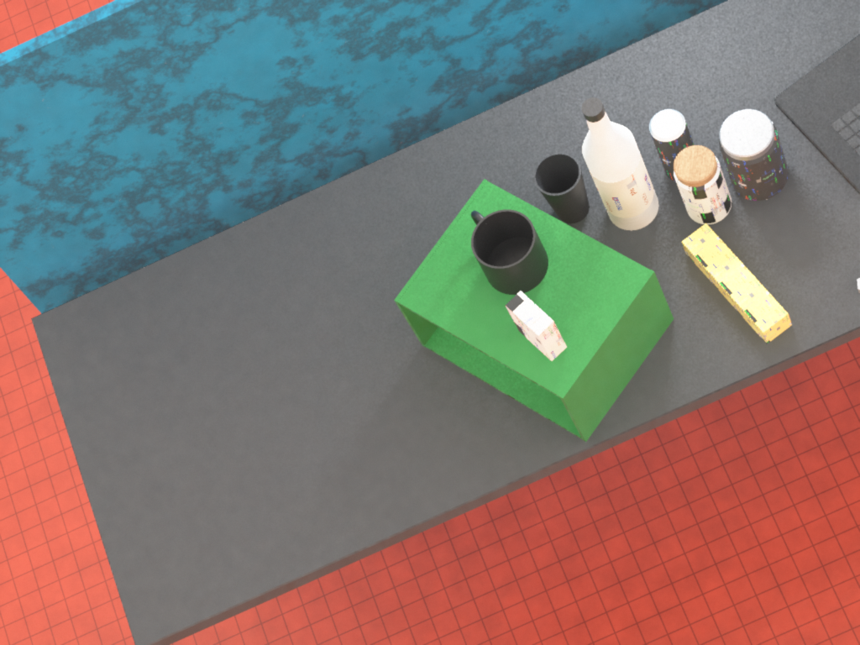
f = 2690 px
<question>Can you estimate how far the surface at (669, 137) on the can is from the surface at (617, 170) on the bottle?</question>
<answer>approximately 0.11m</answer>
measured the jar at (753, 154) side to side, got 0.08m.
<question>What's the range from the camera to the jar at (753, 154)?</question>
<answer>approximately 3.72m</answer>
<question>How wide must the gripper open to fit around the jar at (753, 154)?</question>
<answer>0.08m</answer>
